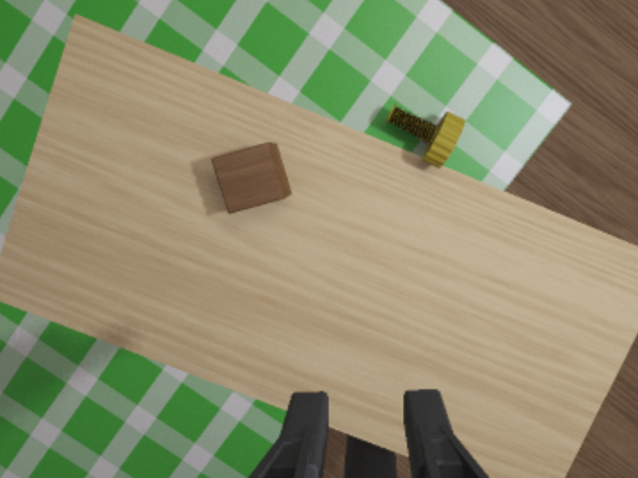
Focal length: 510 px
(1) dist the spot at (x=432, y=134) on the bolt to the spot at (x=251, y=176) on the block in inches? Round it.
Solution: 5
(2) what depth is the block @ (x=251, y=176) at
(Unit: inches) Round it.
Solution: 14
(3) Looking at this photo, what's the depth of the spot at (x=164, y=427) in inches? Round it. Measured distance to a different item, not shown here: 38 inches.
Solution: 17
